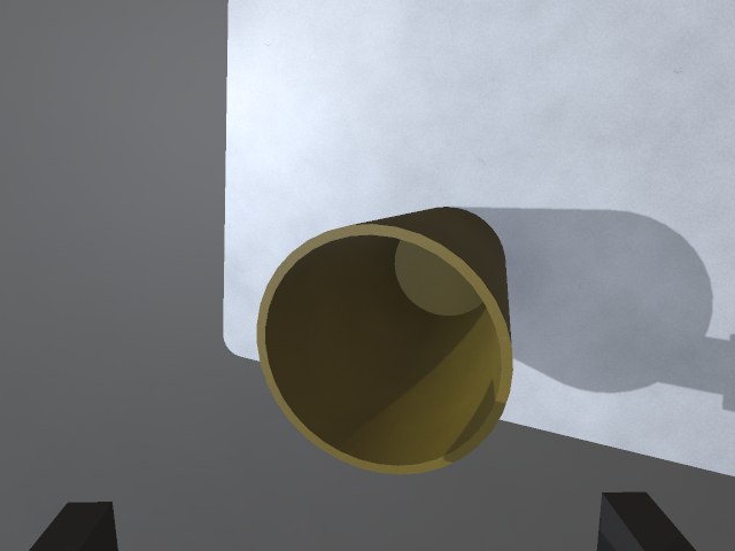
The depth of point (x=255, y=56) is 270 mm.
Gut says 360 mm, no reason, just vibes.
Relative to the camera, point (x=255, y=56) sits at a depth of 270 mm.
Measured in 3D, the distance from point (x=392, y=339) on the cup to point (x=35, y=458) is 307 mm.
